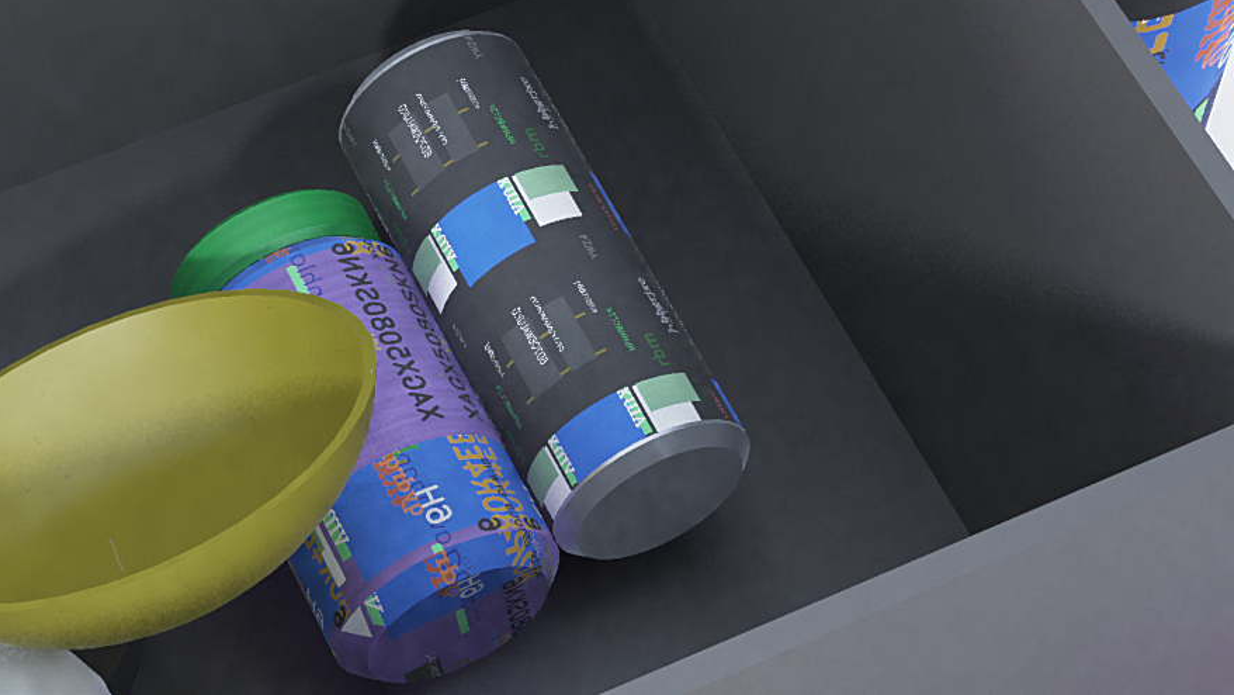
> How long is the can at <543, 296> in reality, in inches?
5.5in
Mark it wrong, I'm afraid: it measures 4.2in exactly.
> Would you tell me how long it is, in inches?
4.2in
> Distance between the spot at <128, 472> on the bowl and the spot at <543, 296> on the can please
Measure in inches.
3.3in
